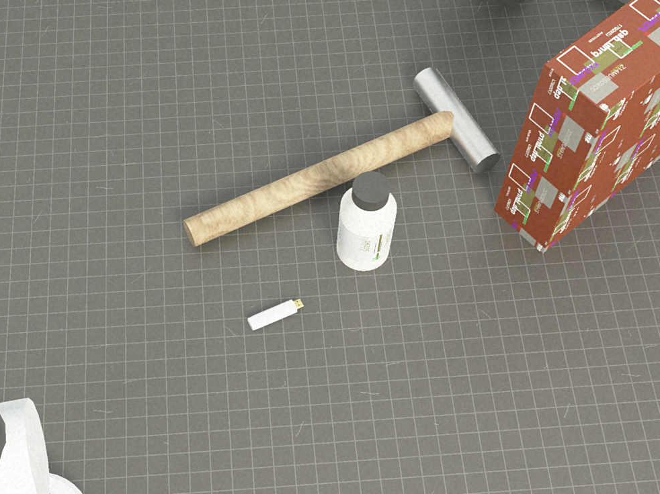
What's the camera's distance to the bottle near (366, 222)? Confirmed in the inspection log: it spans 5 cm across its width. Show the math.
Actual size = 5.0 cm (from the question)
Endpoints: (339, 217), (393, 223)
Size in pixels = √((393 - 339)² + (223 - 217)²) = 54 px
Focal length ≈ 1020 px
Depth = focal length × actual size / size in pixels = 1020 × 5.0 / 54 = 94.4 cm
